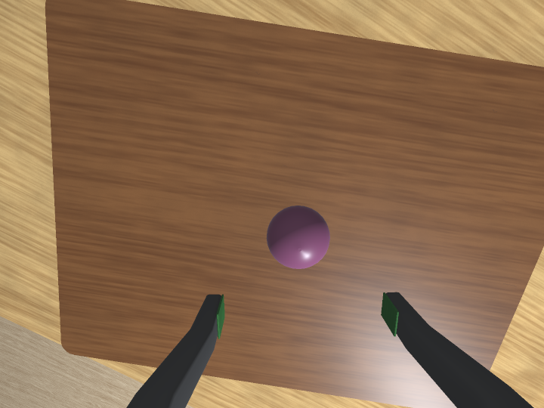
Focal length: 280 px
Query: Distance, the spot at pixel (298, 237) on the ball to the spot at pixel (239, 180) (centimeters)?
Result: 8.5 centimeters
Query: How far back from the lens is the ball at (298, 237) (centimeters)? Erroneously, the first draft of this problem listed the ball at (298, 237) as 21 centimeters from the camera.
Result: 22.8 centimeters
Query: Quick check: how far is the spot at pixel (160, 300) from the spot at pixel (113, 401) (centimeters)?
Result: 128.2 centimeters
